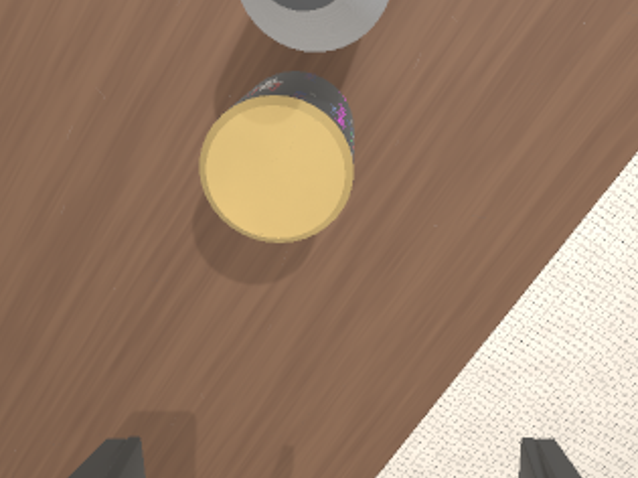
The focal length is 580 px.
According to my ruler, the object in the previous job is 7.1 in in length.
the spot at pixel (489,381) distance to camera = 59.6 in
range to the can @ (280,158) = 10.9 in
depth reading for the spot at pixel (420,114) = 14.6 in
